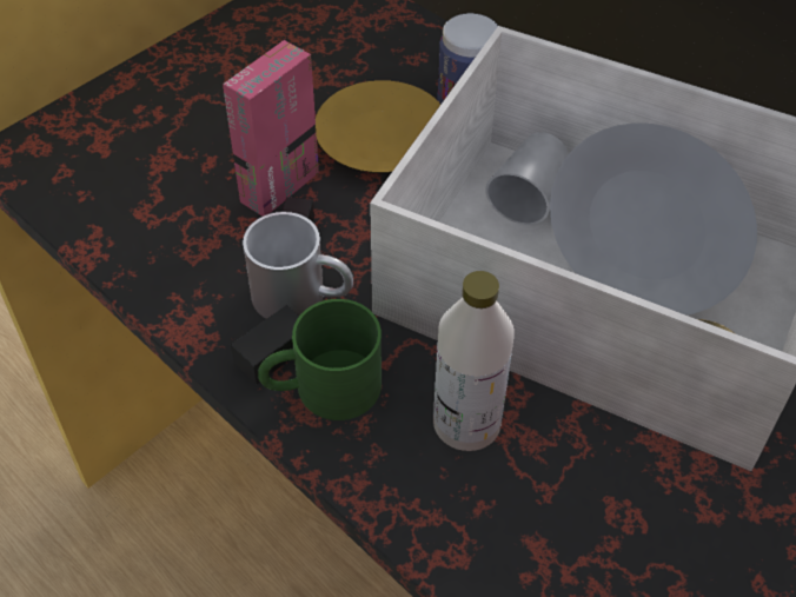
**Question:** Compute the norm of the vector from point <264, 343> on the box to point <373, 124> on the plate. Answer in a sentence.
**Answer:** The distance is about 0.367 m.

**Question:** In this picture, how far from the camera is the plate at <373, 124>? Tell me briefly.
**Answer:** About 1.315 m from the camera.

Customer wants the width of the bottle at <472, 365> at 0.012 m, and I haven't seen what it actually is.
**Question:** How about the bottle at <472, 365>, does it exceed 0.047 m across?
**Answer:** Yes.

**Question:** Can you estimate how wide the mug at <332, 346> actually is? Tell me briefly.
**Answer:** Close to 0.097 m.

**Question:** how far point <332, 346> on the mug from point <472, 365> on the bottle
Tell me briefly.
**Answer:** Roughly 0.214 m.

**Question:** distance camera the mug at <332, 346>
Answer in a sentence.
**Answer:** It's about 1.083 m away.

